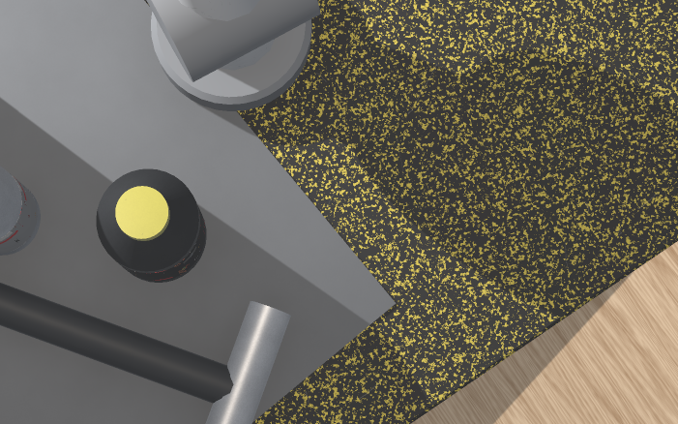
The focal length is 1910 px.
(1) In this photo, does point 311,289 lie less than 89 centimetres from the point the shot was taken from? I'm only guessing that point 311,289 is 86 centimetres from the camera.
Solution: No
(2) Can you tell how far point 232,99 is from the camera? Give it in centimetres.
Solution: 118 centimetres, roughly.
